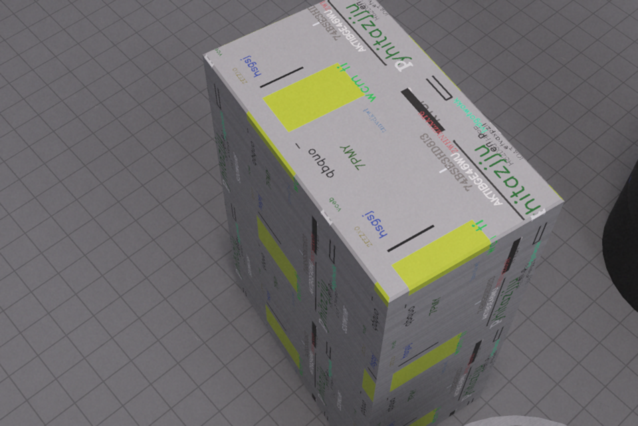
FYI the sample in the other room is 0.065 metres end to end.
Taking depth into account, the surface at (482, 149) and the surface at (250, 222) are 0.102 metres apart.
